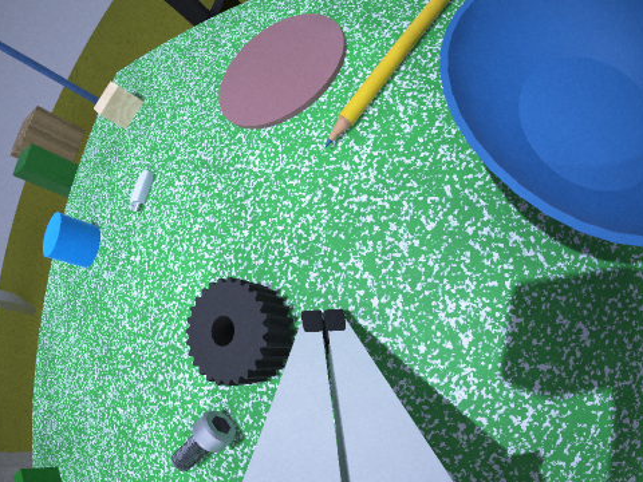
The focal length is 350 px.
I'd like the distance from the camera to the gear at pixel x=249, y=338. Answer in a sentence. The gear at pixel x=249, y=338 is at a depth of 135 millimetres.
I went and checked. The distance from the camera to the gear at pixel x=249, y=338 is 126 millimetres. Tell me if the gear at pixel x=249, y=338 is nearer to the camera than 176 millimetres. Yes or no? yes
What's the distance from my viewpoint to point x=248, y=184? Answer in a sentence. The depth of point x=248, y=184 is 174 millimetres.
